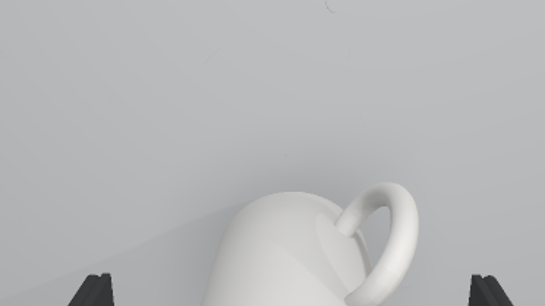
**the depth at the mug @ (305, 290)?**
~19.5 cm.

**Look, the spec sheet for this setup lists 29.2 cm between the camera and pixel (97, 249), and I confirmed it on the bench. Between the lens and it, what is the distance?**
29.2 cm.

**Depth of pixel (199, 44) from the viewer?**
~26 cm.

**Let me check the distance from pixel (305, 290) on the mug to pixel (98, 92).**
~13.9 cm.

